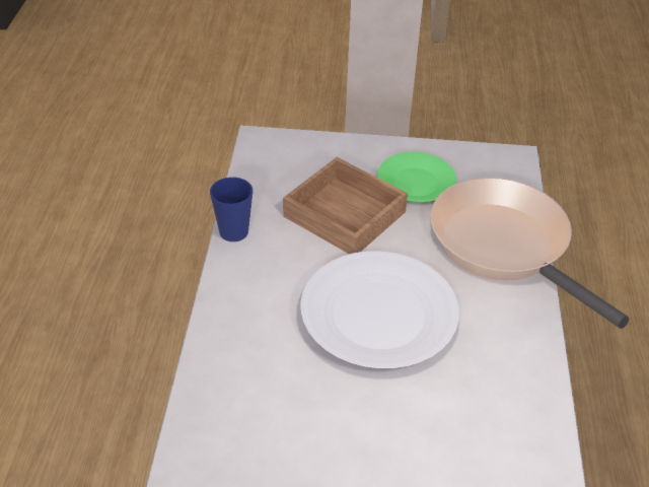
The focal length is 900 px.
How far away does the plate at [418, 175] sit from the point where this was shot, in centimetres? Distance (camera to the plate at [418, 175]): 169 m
It looks closer to 169 centimetres, so I'd double-check that 169 m.
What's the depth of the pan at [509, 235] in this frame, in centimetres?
~157 centimetres
